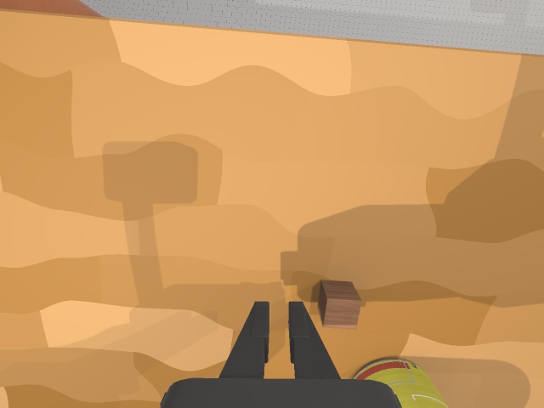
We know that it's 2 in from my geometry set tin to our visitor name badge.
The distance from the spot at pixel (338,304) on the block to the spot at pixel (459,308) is 4 in.
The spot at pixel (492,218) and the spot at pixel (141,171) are 10 in apart.
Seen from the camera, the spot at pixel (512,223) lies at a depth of 8 in.
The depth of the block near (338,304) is 7 in.
